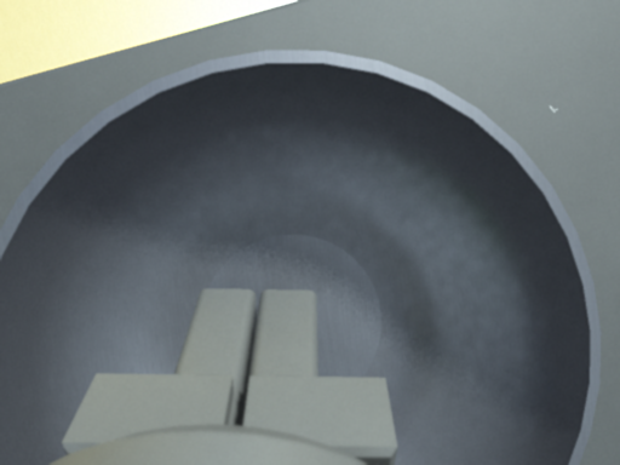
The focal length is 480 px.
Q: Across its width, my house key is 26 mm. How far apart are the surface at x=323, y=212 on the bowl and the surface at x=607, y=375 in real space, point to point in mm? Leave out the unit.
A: 130
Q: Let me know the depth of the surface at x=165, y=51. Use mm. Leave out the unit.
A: 166
